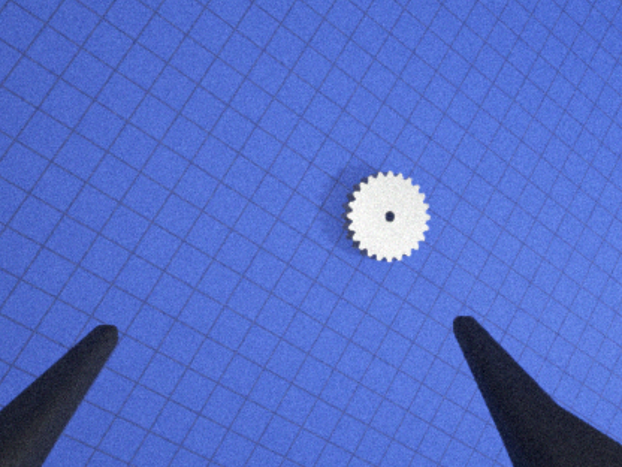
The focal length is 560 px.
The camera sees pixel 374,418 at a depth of 316 mm.
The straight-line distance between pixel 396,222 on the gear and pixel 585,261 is 143 mm.
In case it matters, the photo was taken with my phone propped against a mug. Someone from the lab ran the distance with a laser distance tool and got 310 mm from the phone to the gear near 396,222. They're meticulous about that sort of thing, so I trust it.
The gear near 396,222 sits 310 mm from the camera.
